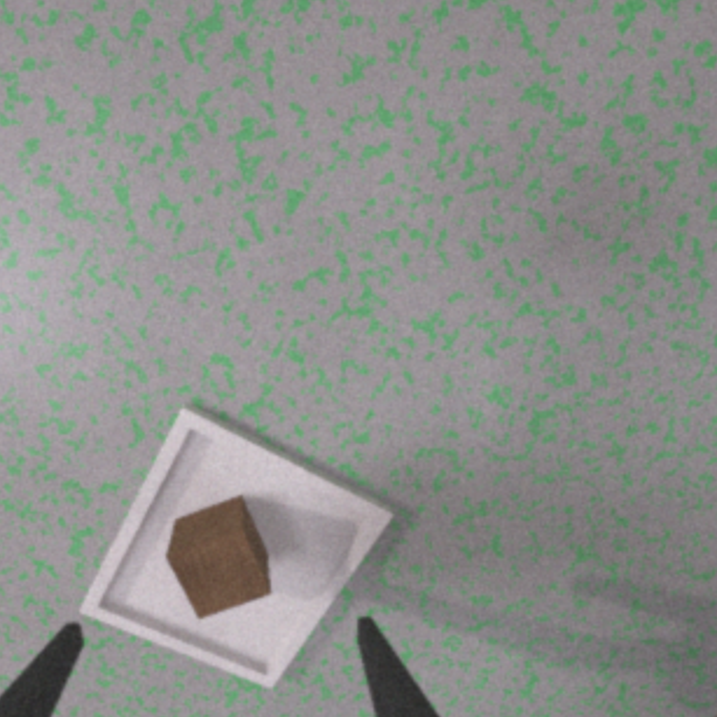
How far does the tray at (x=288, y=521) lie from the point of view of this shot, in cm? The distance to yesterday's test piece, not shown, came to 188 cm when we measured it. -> 22.6
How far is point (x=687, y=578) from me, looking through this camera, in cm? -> 28.4
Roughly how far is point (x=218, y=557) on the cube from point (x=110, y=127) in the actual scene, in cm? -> 16.4
